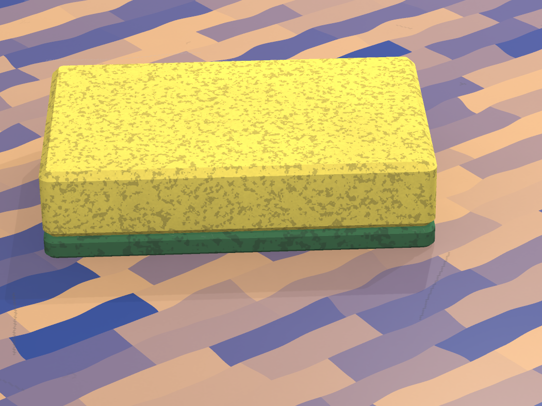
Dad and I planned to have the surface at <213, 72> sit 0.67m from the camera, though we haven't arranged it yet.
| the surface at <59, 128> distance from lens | 0.557m |
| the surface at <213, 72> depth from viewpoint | 0.586m |
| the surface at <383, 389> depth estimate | 0.492m |
